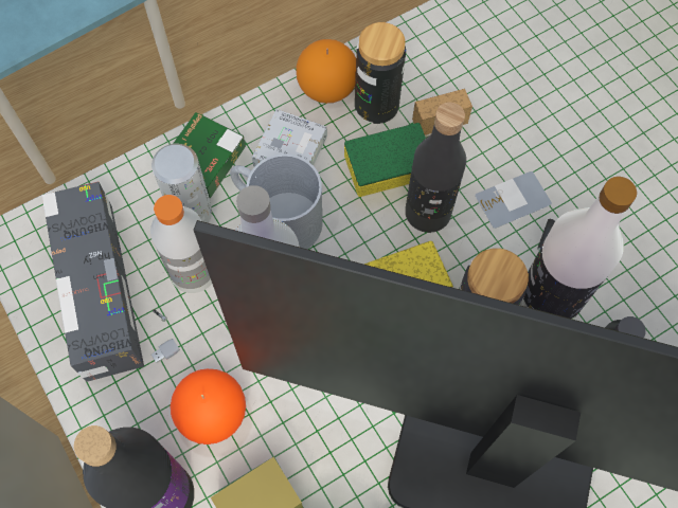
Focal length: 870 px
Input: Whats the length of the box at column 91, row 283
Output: 22.8cm
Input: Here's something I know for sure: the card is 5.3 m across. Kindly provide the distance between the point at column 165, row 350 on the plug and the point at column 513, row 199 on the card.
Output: 47.8cm
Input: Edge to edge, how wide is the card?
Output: 5.3 m can't be right. It looks like about 5.3cm.
